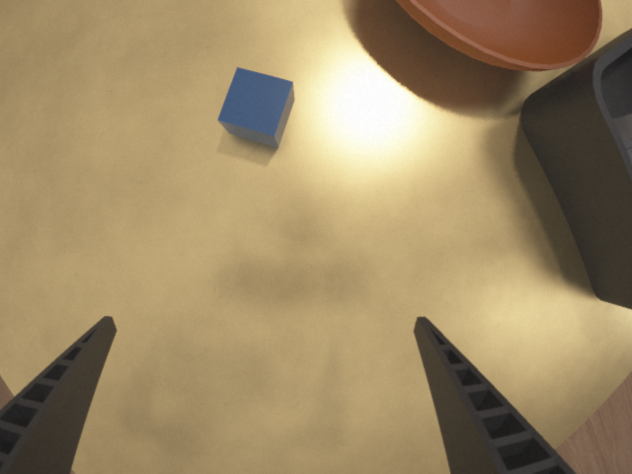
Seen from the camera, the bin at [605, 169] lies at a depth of 6.5 inches.
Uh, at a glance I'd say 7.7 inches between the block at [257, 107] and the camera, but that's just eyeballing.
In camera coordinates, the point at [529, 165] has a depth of 8.9 inches.
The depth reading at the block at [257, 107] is 7.4 inches.
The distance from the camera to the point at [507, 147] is 8.9 inches.
